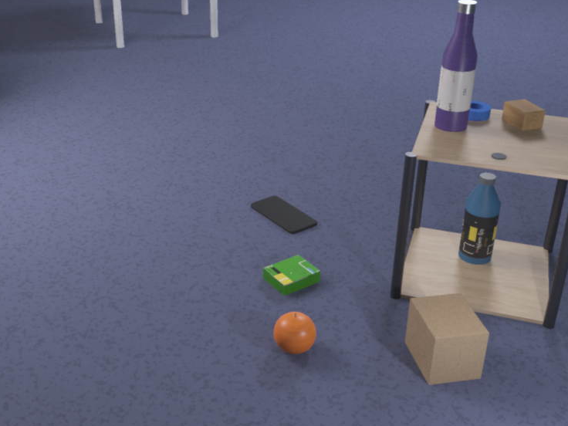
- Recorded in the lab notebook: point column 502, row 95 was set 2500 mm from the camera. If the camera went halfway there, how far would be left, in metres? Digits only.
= 1.25
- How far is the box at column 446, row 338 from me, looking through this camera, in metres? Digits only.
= 1.227
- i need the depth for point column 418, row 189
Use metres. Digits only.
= 1.661
